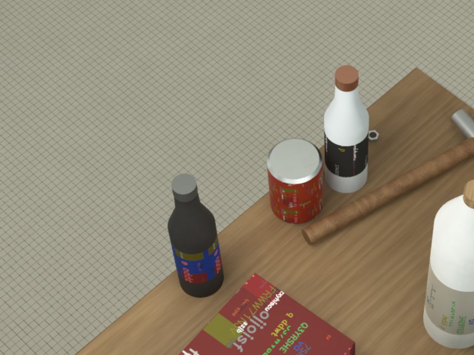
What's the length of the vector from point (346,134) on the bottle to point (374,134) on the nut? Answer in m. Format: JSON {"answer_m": 0.17}
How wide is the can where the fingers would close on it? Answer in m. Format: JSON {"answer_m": 0.07}
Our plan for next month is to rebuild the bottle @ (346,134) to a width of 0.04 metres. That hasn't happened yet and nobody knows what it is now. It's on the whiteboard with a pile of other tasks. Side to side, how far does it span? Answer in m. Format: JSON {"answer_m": 0.06}
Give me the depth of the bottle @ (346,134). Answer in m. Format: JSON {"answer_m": 1.67}
